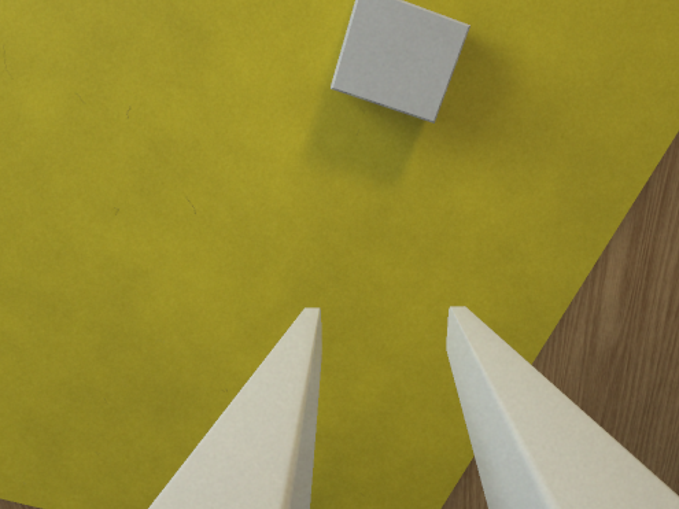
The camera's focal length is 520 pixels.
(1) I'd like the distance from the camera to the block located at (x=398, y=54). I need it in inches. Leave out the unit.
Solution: 7.3
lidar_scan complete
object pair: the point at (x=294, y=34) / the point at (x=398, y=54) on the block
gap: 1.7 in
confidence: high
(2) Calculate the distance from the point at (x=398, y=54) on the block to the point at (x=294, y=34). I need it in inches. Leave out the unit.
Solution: 1.7
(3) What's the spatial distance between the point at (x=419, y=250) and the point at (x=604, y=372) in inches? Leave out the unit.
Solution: 4.9
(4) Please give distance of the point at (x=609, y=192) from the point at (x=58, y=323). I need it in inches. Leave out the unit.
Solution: 10.3
